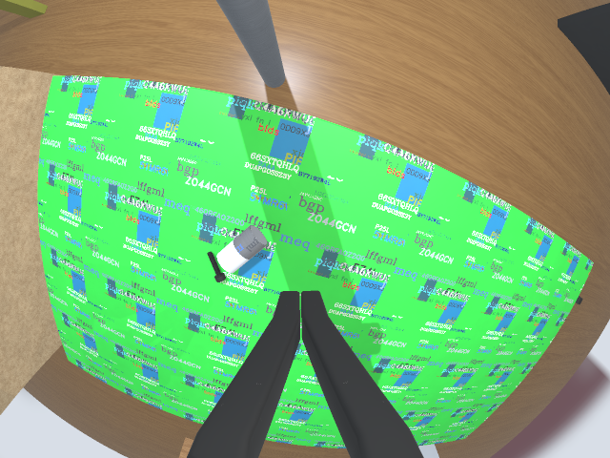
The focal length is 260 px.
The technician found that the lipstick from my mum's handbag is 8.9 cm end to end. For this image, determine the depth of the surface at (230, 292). Approximately 36.3 cm.
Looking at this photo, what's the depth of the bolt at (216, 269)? Approximately 34.1 cm.
